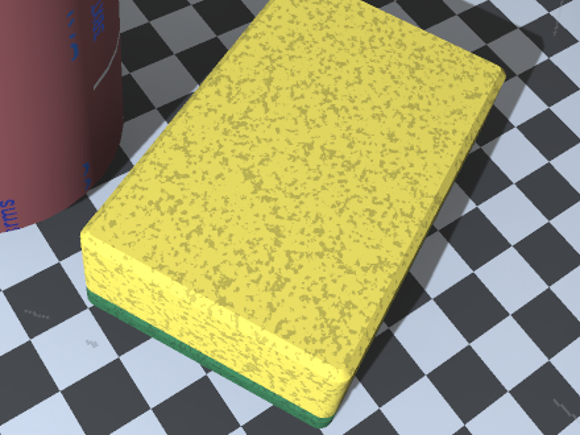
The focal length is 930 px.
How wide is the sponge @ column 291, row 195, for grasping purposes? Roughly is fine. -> 7 centimetres
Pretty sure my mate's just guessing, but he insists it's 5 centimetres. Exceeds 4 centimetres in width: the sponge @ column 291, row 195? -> yes
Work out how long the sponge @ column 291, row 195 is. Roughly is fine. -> 10 centimetres
